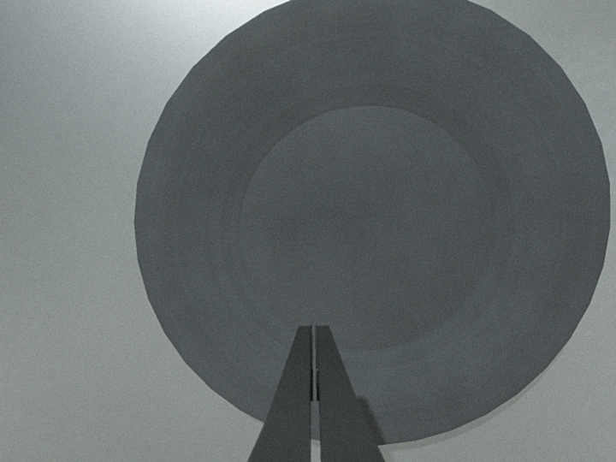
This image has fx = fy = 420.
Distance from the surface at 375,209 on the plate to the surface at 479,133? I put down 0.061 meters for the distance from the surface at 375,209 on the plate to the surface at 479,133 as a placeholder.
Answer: 0.057 meters
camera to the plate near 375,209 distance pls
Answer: 0.2 meters
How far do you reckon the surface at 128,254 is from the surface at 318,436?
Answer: 0.135 meters
